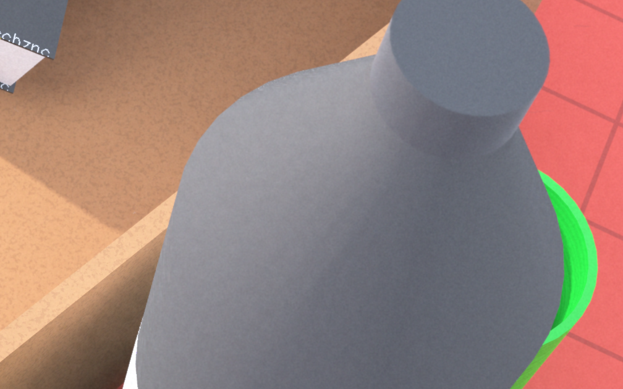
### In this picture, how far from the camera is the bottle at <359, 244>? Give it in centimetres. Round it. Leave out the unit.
34

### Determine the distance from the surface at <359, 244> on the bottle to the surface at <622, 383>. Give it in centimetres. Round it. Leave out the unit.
33

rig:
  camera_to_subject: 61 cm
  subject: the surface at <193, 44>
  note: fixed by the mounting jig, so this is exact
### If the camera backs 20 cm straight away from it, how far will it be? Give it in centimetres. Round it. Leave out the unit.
81

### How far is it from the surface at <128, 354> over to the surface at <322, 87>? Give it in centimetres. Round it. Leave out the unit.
23

